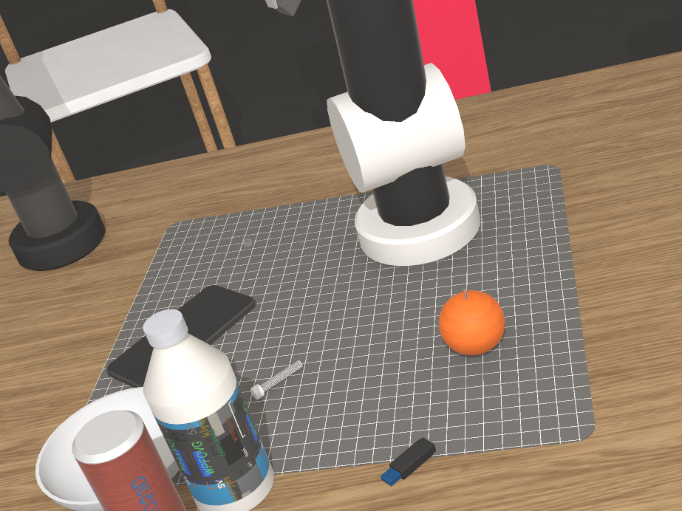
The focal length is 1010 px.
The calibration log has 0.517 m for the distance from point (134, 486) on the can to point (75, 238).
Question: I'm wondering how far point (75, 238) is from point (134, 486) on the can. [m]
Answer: Measured in 3D, the distance from point (134, 486) on the can to point (75, 238) is 0.517 m.

